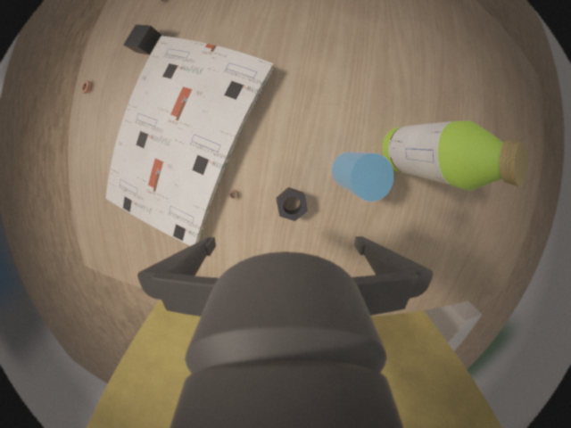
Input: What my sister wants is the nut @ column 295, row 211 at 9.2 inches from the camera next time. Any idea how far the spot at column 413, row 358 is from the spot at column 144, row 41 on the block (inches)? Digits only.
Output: 40.4
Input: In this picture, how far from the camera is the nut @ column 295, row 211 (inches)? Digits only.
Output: 9
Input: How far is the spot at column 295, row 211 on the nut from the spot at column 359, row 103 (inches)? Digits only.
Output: 5.9
